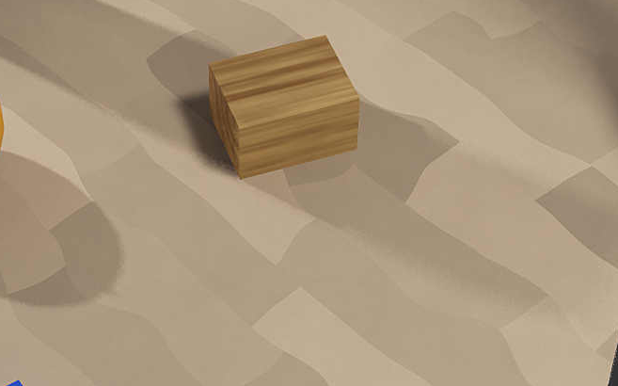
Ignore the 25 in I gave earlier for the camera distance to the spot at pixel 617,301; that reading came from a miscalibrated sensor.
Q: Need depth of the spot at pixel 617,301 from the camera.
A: 32.4 in
